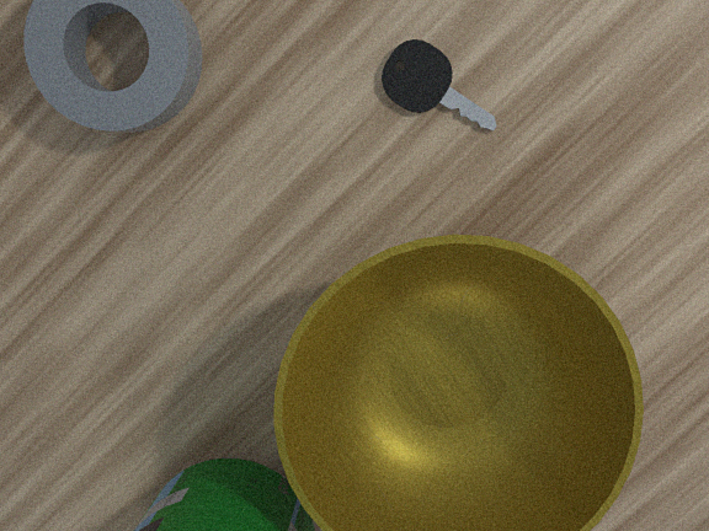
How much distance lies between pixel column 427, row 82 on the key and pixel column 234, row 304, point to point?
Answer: 12.2 cm
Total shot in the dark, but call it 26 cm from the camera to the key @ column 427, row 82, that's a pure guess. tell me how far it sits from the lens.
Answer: 28 cm
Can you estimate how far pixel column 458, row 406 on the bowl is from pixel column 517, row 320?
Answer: 4.6 cm
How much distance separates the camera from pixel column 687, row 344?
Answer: 29.4 cm
